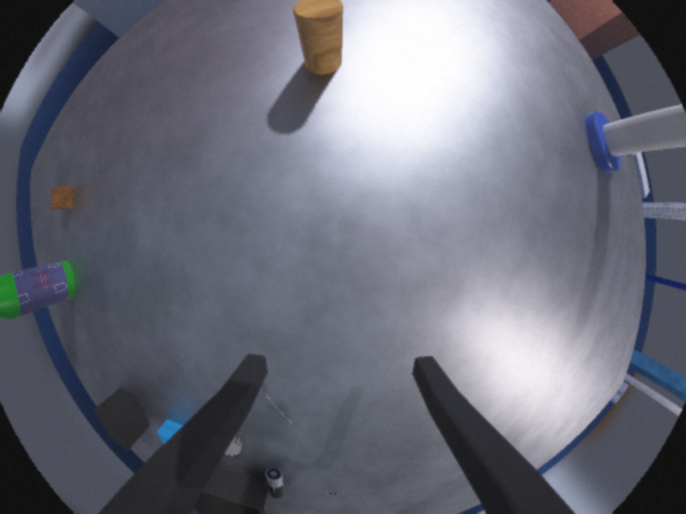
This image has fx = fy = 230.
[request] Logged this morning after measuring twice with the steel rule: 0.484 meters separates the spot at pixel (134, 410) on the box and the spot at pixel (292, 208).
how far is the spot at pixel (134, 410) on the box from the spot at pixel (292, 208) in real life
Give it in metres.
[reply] 0.484
